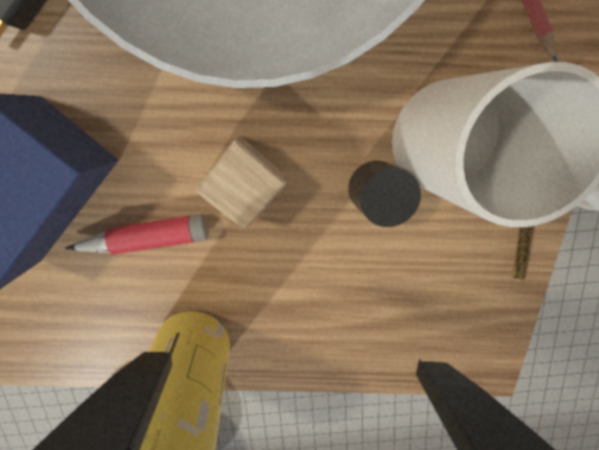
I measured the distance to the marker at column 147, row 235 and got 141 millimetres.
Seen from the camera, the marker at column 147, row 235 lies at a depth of 141 millimetres.
